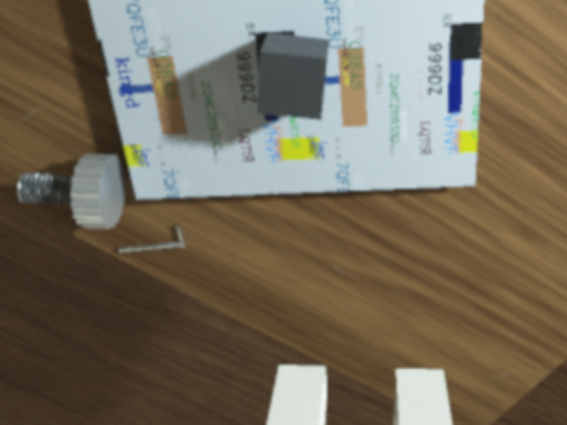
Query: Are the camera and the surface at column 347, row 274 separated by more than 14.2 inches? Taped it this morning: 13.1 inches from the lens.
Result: No.
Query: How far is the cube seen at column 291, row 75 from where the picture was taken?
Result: ~9.5 inches.
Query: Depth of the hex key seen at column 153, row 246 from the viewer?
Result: ~13.1 inches.
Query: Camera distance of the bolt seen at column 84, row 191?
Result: ~11.1 inches.
